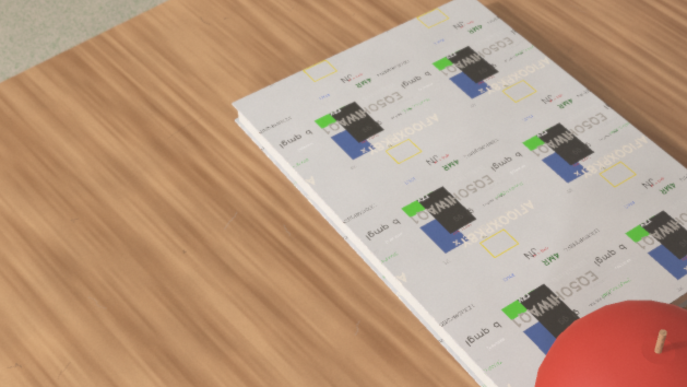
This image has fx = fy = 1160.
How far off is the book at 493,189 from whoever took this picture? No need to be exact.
51 centimeters.
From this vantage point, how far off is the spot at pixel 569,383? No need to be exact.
38 centimeters.
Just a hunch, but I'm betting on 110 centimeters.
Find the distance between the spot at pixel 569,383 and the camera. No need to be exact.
38 centimeters.
